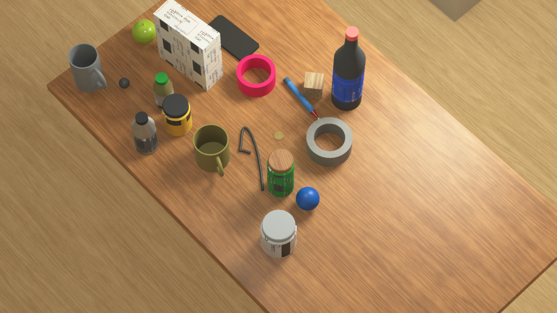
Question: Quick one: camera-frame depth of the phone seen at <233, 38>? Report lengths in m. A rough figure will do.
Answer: 3.3 metres

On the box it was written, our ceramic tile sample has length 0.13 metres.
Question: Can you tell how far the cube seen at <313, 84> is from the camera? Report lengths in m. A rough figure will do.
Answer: 3.2 metres

